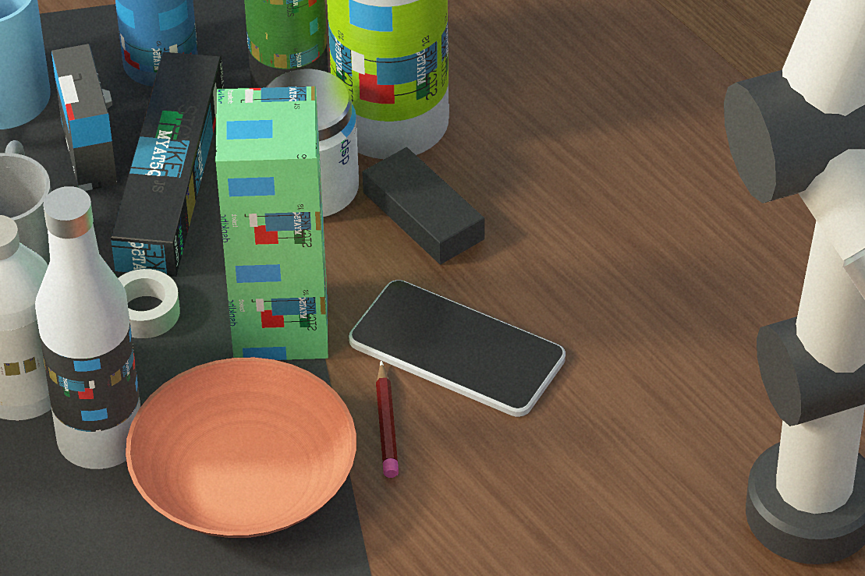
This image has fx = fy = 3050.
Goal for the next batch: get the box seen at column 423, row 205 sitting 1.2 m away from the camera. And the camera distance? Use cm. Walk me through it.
Real span: about 4.6 cm
Opposite edges: (402, 228), (444, 182)
Span in pixels = sqrt((444 - 402)^2 + (228 - 182)^2) = 62 px
Depth = focal length * real span / span in pixels = 3050 * 4.6 / 62 = 226.3 cm
